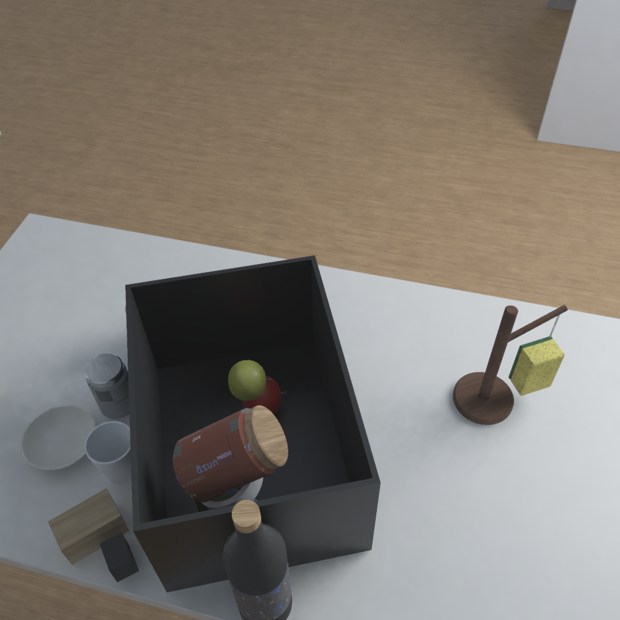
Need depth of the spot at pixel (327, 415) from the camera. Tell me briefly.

About 114.4 centimetres from the camera.

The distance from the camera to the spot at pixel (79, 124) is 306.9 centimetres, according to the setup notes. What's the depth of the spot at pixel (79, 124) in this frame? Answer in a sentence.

The answer is 306.9 centimetres.

